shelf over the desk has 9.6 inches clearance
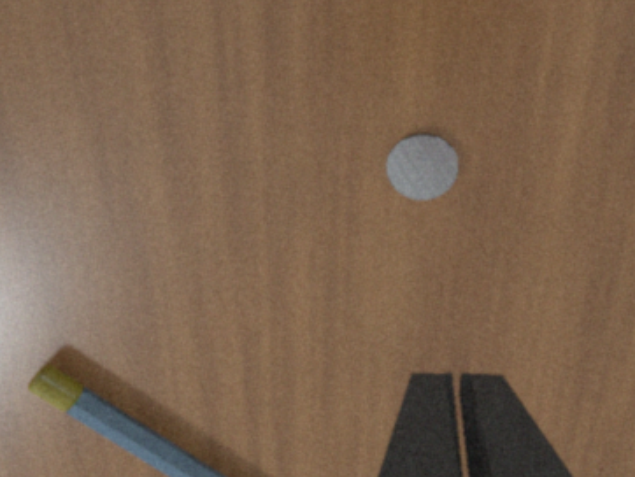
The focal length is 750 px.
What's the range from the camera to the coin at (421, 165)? Somewhere near 7.3 inches.
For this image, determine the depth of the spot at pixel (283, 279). Maybe 8.2 inches.
